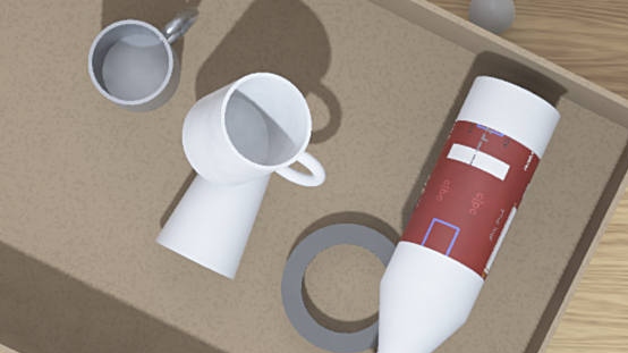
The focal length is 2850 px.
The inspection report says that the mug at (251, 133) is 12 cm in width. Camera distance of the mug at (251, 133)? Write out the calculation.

True span ≈ 12.0 cm (from the question)
Endpoints: (183, 129), (310, 129)
Apparent span = 310 - 183 = 127 px
Distance from the camera = focal length · true span / apparent span = 2850 · 12.0 / 127 = 269.3 cm
